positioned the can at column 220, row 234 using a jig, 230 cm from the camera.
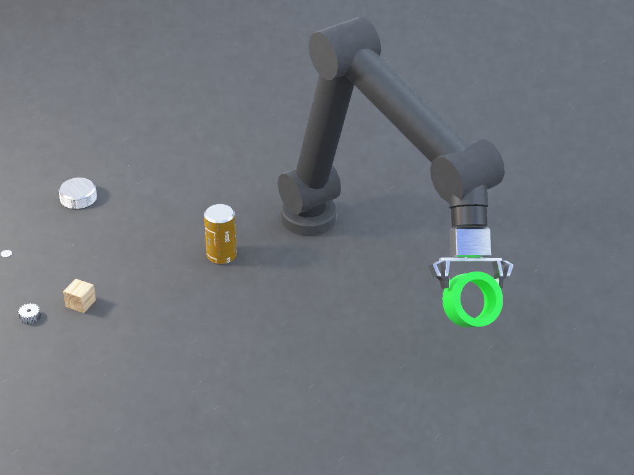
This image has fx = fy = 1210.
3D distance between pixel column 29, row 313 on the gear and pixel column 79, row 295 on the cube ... 10 cm
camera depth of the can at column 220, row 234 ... 230 cm
